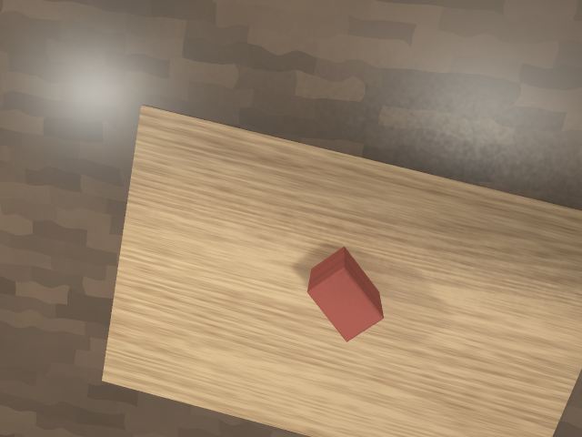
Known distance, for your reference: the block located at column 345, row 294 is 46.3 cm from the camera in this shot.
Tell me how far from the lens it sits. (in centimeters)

46.3 cm

